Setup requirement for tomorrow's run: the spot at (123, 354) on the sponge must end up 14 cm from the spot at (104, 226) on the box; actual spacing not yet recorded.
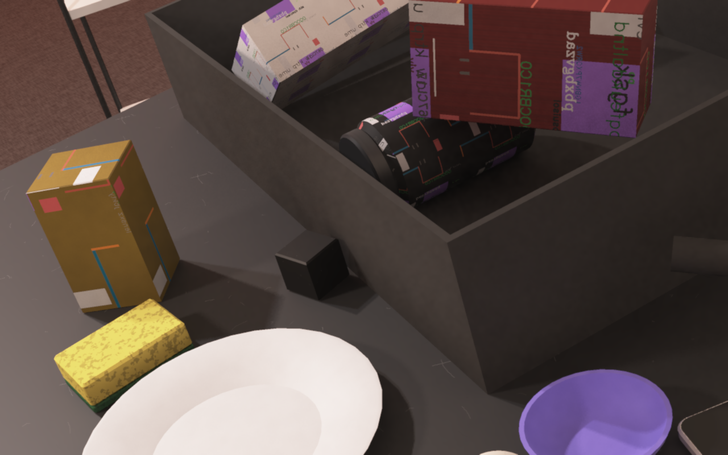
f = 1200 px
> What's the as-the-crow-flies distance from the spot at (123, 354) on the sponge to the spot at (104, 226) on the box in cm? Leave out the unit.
11.4
